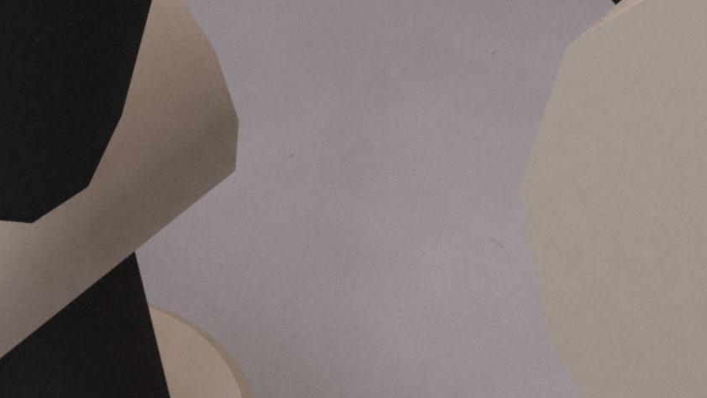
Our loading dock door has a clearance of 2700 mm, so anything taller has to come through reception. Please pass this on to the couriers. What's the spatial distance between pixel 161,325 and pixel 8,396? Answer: roughly 113 mm
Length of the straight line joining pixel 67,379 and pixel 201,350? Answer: My estimate is 100 mm.
